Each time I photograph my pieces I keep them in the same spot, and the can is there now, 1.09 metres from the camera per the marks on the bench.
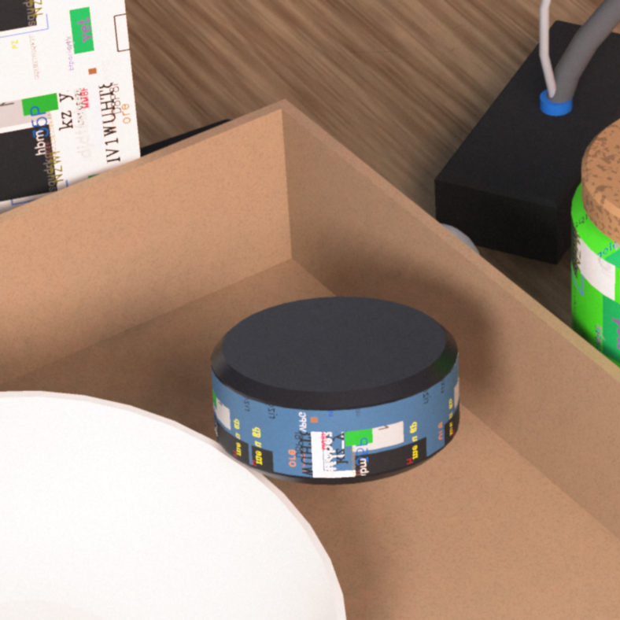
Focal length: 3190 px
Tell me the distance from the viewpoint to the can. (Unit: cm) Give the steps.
Depth ≈ 109.0 cm (given)
No estimate is needed, so the answer is 109.0 cm.
